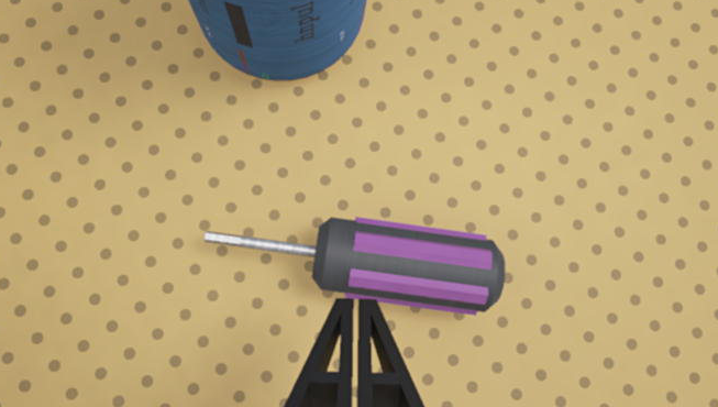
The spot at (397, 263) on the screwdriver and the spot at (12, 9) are 14.4 cm apart.
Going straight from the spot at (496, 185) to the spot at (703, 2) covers 9.7 cm.
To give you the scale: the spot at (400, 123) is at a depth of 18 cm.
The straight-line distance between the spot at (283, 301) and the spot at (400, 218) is 4.3 cm.
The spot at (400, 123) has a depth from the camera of 18 cm.
